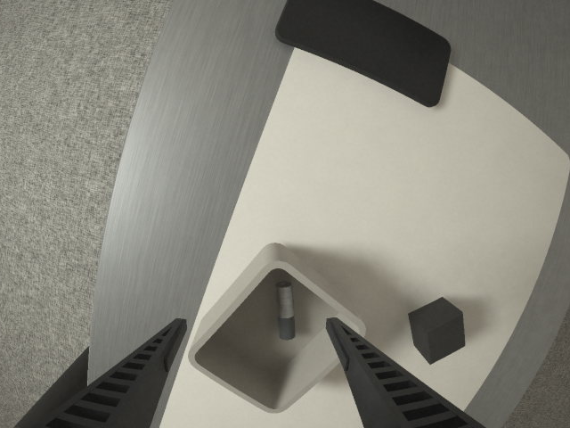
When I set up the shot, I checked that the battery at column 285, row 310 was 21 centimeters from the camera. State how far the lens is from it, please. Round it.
21 centimeters
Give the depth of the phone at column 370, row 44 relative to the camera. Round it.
20 centimeters
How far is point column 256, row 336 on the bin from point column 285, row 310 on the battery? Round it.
4 centimeters
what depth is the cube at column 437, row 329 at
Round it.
20 centimeters
